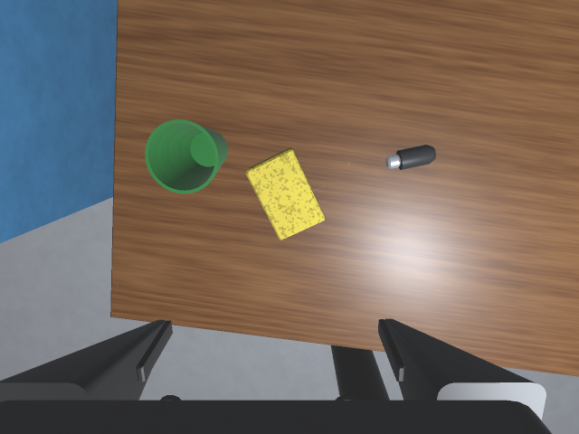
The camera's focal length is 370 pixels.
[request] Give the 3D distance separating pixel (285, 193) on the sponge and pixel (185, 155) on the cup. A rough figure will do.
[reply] ~12 cm
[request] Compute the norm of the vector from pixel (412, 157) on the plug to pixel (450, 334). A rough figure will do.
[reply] ~25 cm
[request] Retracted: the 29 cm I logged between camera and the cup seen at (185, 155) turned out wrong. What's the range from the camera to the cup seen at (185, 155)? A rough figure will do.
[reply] ~41 cm
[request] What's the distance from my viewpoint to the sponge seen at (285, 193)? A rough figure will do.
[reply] ~41 cm
